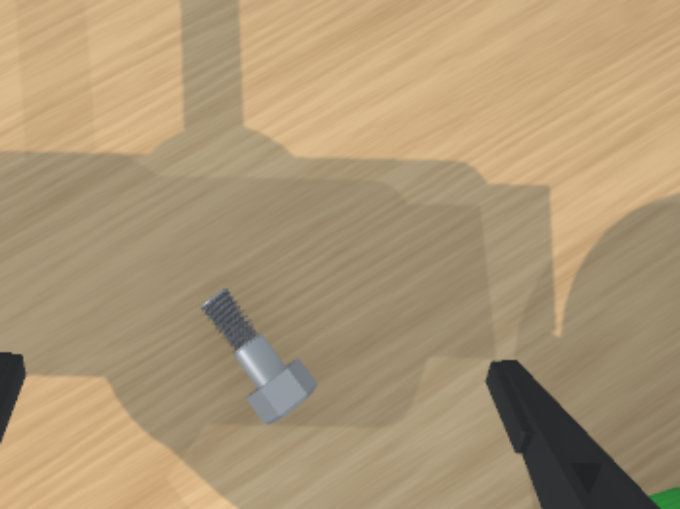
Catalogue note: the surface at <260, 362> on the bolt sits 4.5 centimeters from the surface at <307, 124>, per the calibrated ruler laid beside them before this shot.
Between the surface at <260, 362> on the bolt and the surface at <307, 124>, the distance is 4.5 centimeters.
